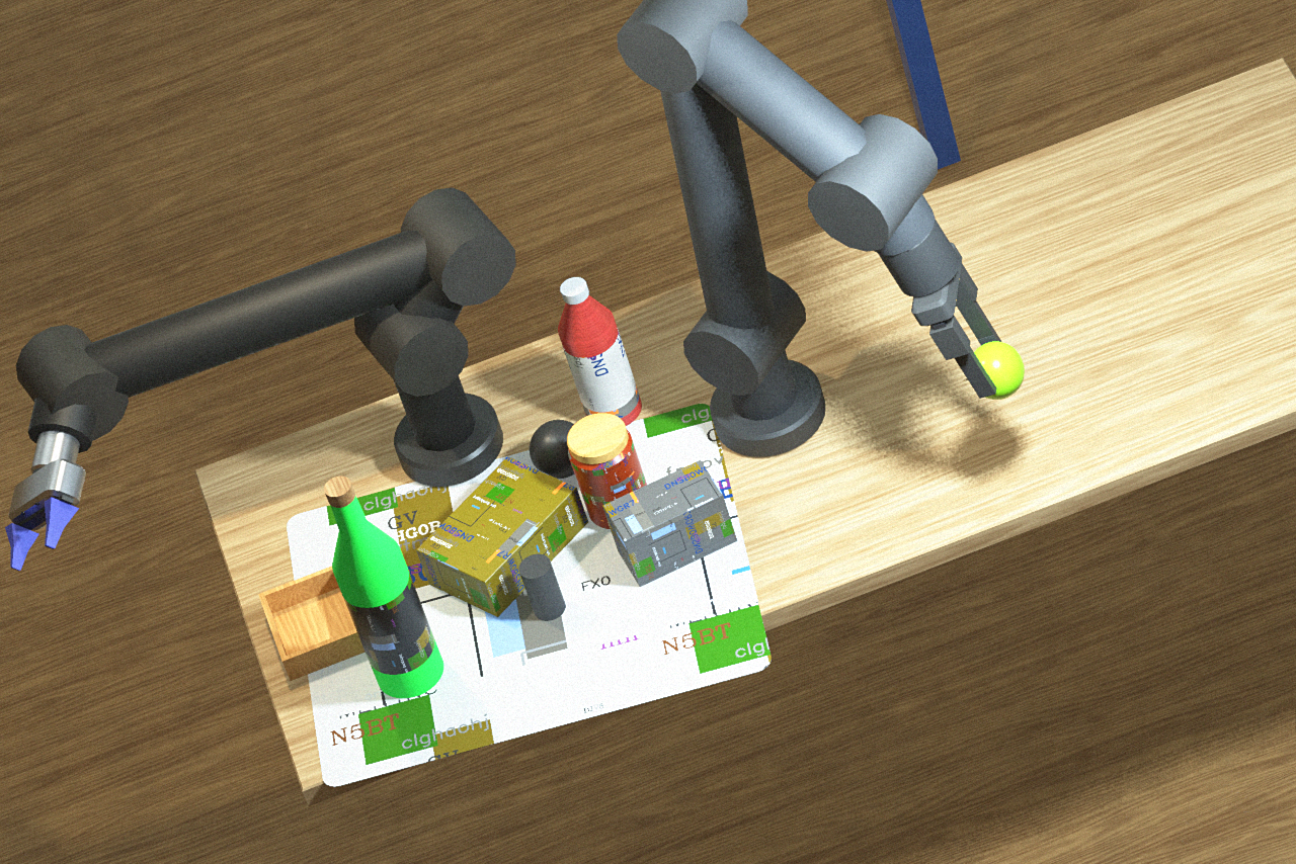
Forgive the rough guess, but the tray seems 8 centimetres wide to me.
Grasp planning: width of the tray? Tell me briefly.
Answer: The true width of the tray is 9 centimetres.
